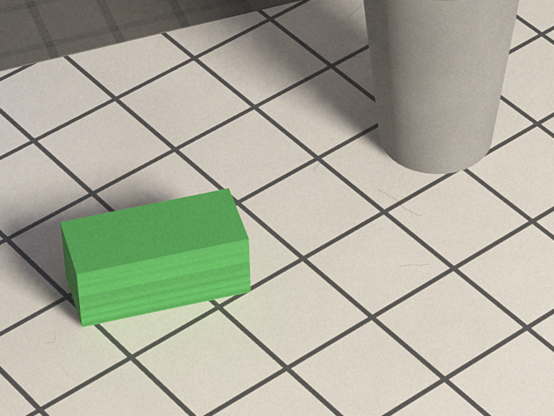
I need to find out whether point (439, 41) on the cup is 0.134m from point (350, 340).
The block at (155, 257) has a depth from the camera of 1.009m.
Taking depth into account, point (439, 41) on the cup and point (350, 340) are 0.13m apart.
